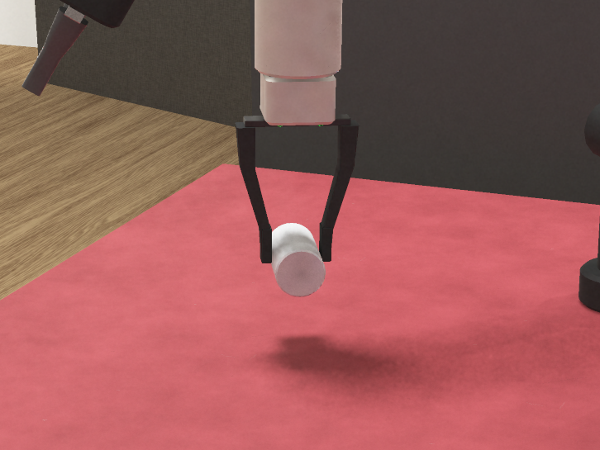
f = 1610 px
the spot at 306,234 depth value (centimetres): 140.3
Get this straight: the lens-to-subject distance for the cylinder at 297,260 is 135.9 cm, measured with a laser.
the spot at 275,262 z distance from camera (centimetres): 136.9
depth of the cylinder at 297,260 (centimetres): 135.9
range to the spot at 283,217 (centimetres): 178.2
